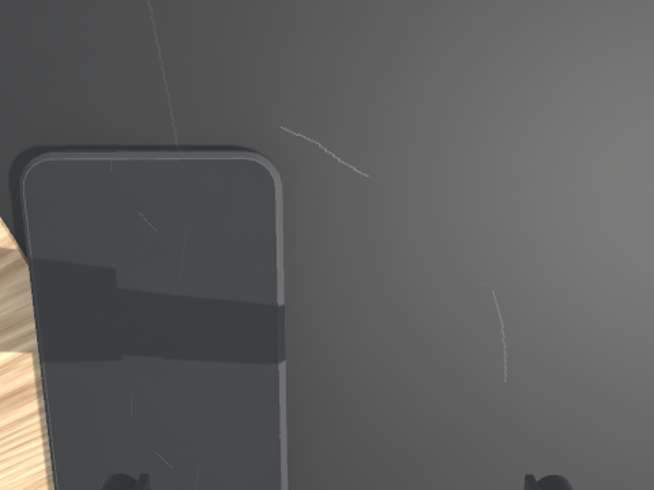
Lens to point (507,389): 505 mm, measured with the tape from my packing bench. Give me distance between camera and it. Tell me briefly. Using the given value, 505 mm.
